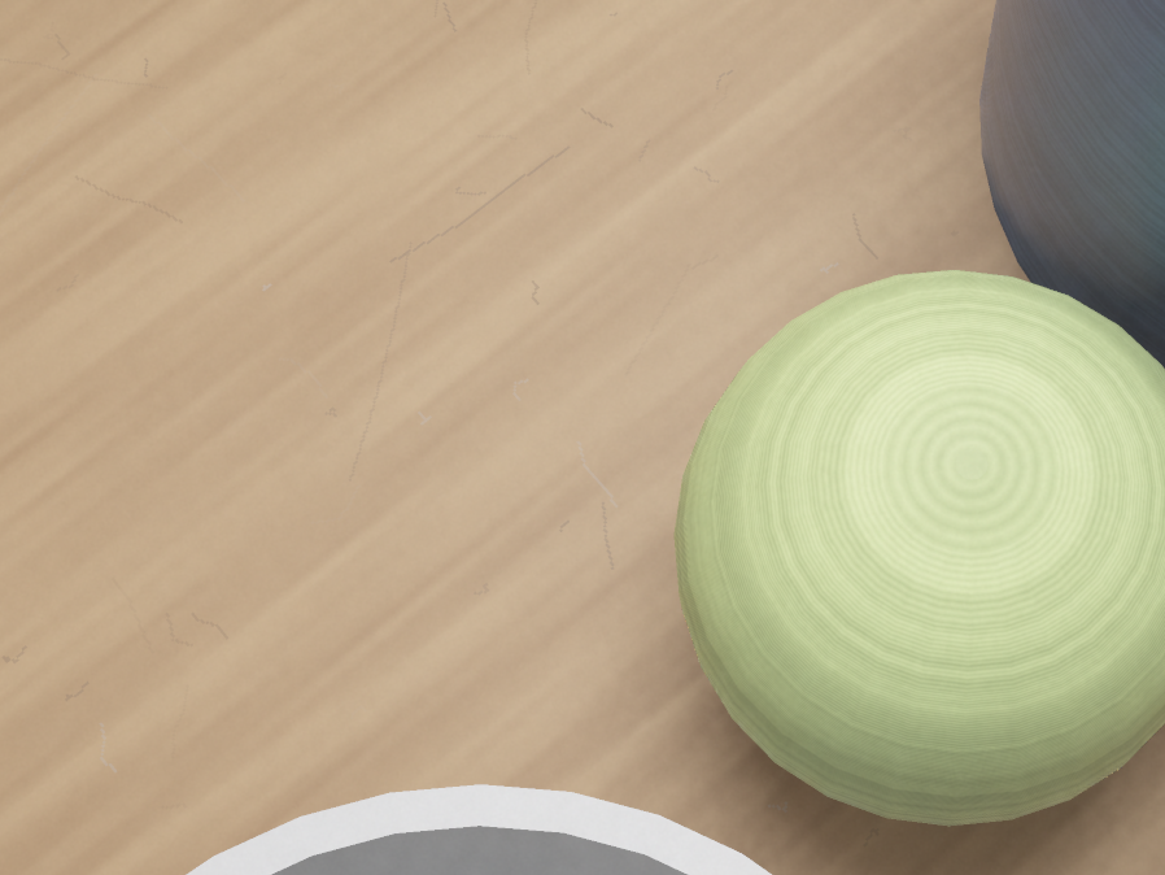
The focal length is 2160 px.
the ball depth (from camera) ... 18.8 centimetres
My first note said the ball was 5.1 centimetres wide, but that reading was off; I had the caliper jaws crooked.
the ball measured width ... 5.2 centimetres
